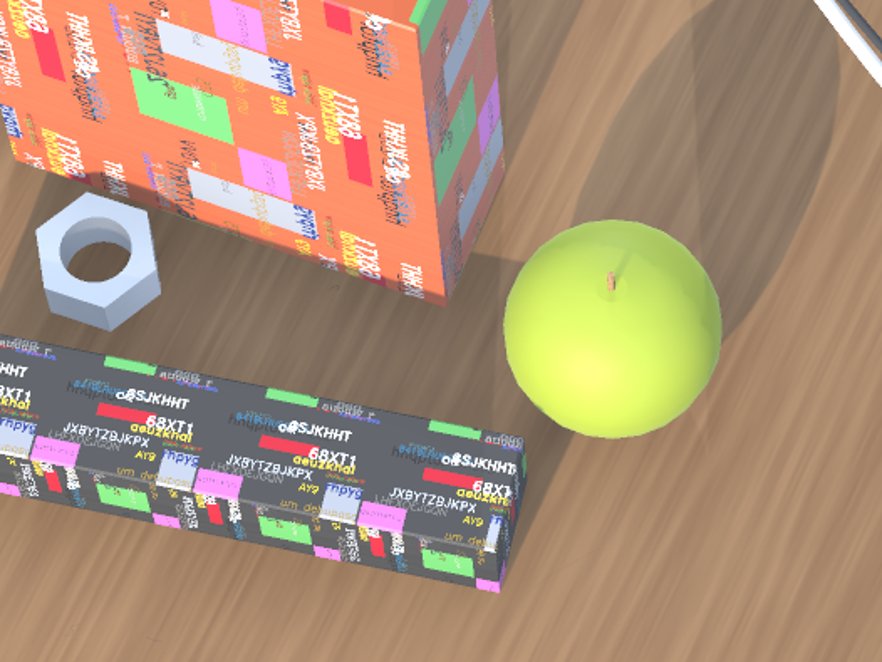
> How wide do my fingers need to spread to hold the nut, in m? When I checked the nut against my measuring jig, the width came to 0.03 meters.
0.03
